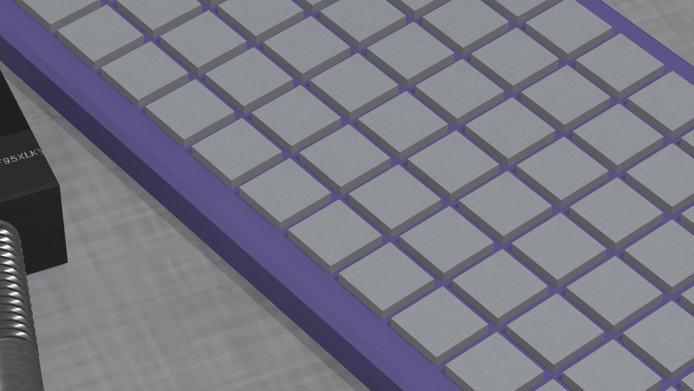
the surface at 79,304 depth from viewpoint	66cm
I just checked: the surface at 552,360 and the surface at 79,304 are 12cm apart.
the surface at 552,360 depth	63cm
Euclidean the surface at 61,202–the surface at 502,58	12cm
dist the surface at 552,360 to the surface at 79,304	12cm
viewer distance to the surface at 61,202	66cm
